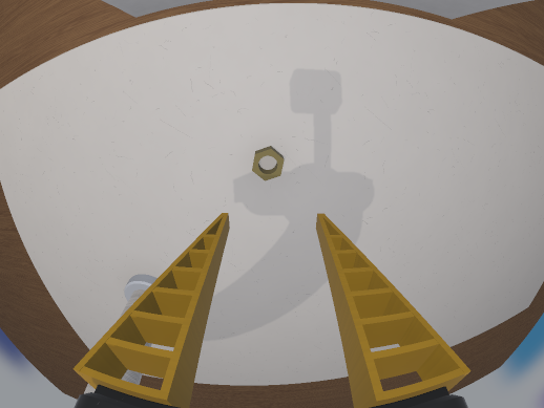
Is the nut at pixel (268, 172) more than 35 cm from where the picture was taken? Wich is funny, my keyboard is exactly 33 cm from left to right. Nope.
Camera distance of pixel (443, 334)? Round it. Approximately 47 cm.
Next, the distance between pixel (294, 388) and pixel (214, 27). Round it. Approximately 259 cm.
